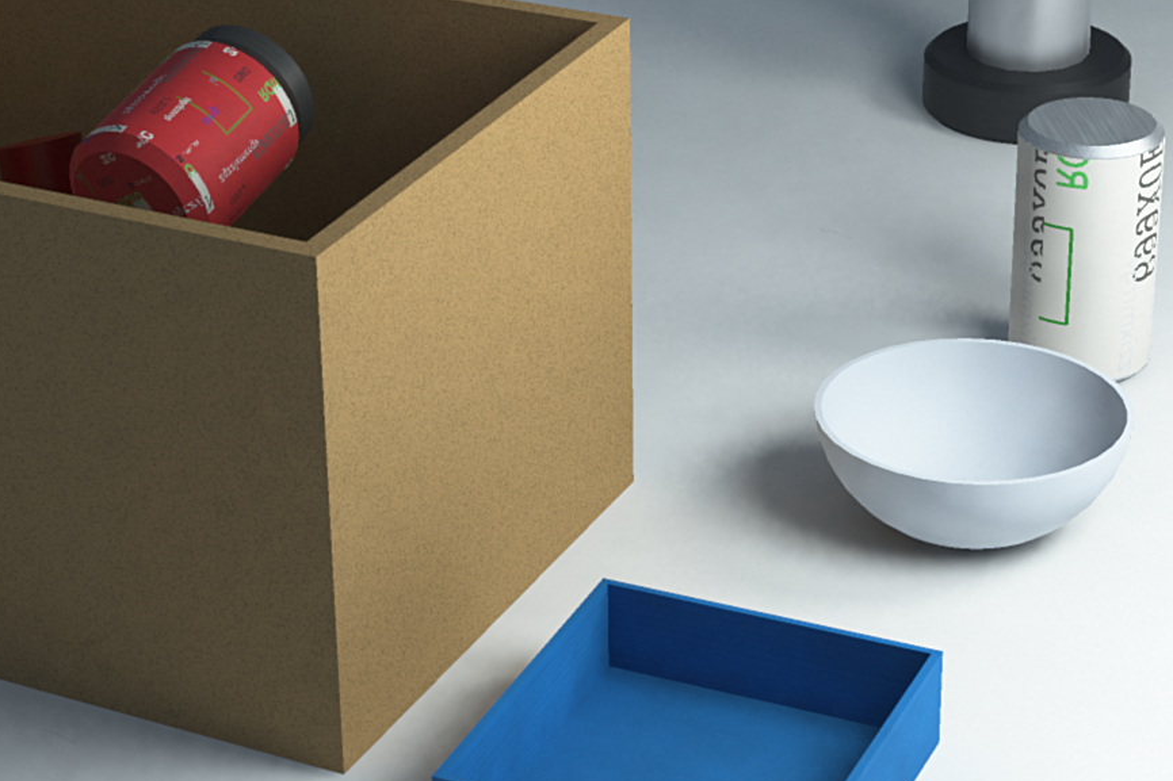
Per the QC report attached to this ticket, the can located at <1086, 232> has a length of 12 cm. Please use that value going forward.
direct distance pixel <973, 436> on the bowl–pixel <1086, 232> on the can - 11 cm
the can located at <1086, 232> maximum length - 12 cm
